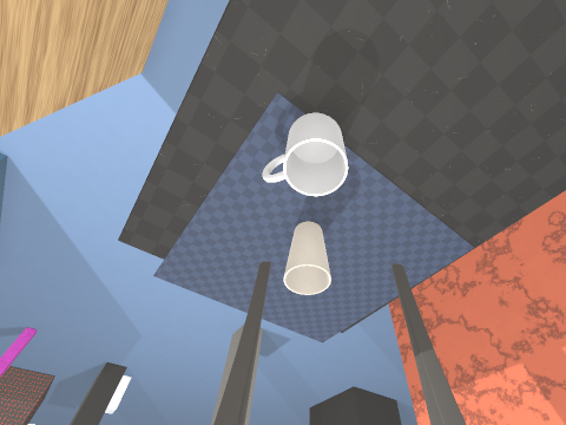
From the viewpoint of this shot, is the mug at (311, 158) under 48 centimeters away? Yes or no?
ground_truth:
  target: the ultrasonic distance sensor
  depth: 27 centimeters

Yes.

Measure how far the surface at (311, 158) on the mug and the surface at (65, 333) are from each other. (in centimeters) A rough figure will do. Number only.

243

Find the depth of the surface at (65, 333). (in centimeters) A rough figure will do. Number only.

209

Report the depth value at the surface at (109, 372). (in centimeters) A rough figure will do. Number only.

230

